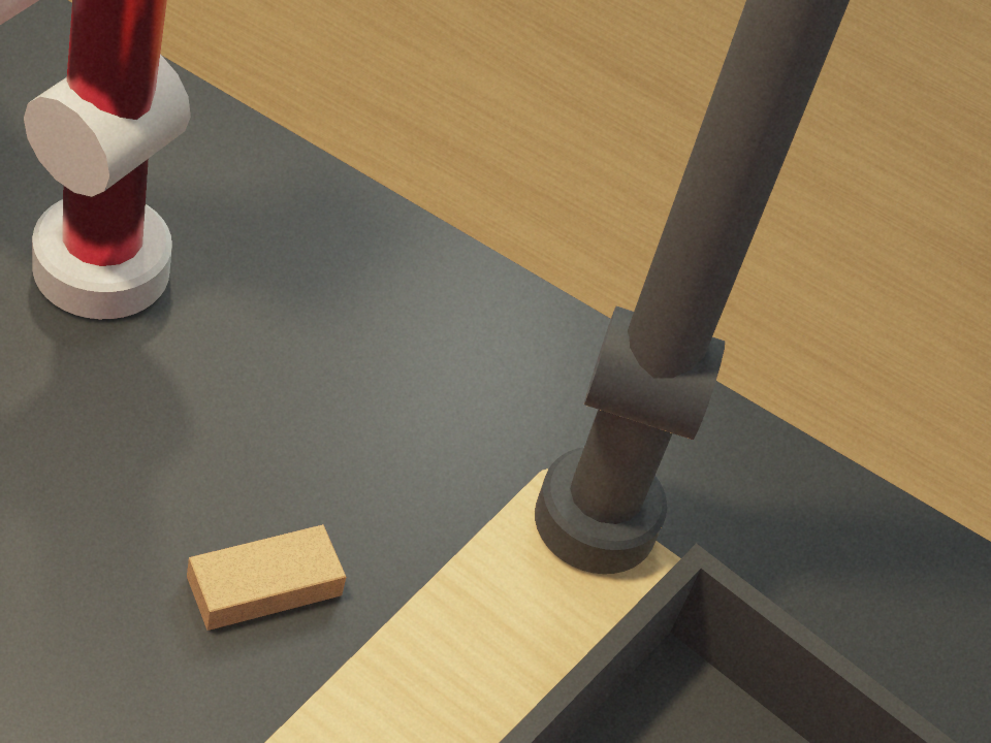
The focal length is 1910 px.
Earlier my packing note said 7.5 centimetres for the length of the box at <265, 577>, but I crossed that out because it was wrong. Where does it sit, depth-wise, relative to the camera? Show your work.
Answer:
Real span ≈ 8.8 cm
Edge pixels: (194, 595), (336, 557)
Span in pixels = √((336 − 194)² + (595 − 557)²) = 147 px
Distance from the camera = focal length × real span / span in pixels = 1910 × 8.8 / 147 = 114.3 cm
